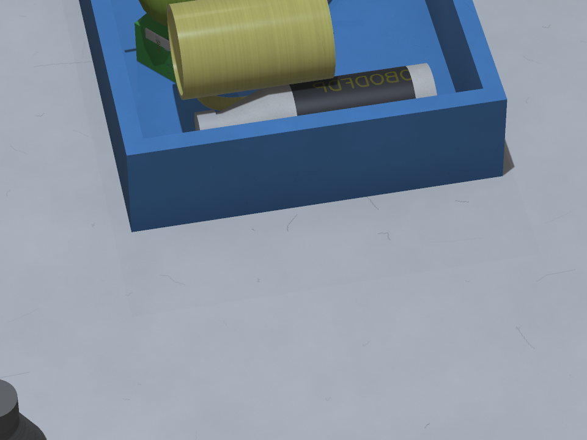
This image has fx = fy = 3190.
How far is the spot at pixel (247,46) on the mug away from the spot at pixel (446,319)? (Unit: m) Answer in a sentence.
The vector from the spot at pixel (247,46) on the mug to the spot at pixel (446,319) has a length of 0.23 meters.
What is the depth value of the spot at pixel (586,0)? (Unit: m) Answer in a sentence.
Measured from the camera, the spot at pixel (586,0) is 2.32 meters away.
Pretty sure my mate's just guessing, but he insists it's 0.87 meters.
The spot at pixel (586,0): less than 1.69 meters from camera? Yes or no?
No
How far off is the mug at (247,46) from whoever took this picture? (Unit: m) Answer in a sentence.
In camera coordinates, the mug at (247,46) has a depth of 2.15 meters.
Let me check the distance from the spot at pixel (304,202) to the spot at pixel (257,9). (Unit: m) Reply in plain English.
Straight-line distance, the spot at pixel (304,202) to the spot at pixel (257,9): 0.14 meters.
